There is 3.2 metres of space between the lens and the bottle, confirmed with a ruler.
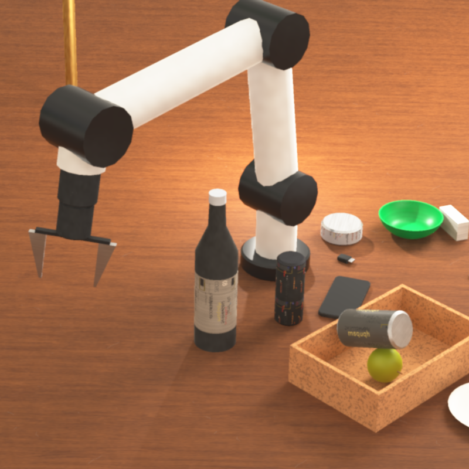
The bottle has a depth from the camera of 3.2 metres.
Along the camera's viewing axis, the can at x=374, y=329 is 3.13 metres out.
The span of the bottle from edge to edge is 0.1 metres.
